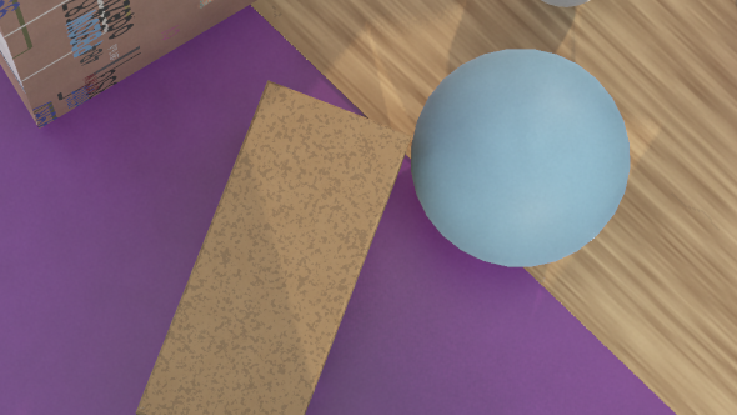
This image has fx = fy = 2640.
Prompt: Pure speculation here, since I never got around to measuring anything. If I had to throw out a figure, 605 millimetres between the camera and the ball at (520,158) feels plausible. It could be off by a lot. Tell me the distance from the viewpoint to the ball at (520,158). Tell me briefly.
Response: I'd say 776 millimetres.

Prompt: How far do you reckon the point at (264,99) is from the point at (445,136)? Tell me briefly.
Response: About 55 millimetres, straight-line.

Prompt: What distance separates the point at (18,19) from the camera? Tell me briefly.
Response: The point at (18,19) sits about 702 millimetres away.

